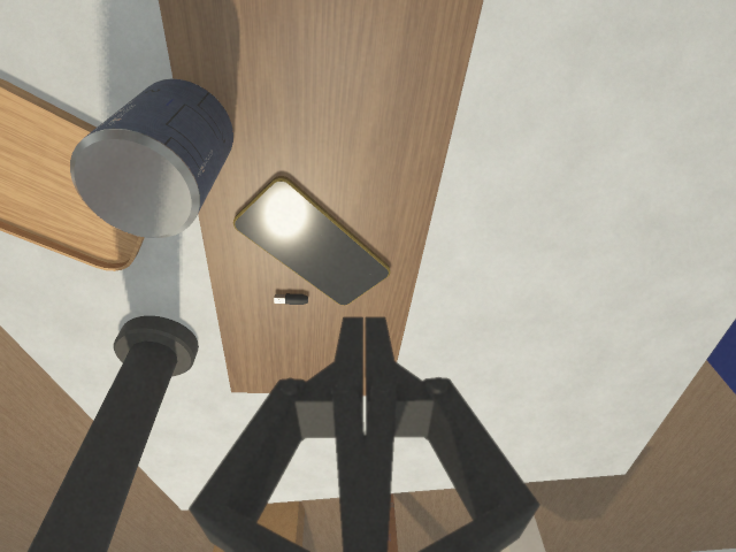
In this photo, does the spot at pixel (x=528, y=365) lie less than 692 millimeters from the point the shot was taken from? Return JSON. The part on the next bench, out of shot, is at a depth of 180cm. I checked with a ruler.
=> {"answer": true}
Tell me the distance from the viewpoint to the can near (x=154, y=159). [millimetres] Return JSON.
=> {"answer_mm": 237}
